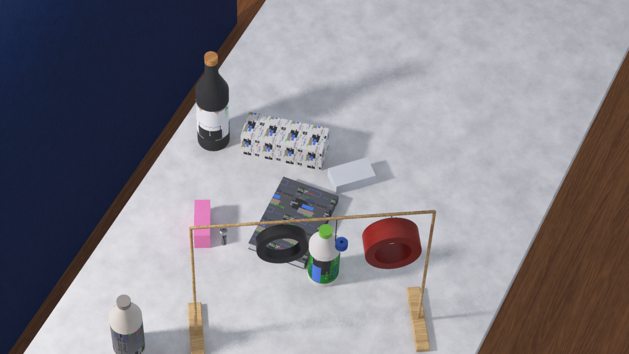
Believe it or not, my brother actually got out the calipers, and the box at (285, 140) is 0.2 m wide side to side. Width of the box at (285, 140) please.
0.2 m
